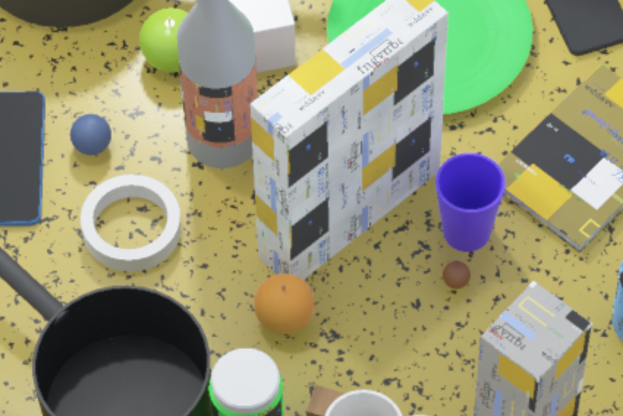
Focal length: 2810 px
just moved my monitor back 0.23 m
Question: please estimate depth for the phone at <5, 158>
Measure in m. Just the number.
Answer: 2.9

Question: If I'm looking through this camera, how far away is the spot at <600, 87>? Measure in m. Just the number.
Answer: 2.93

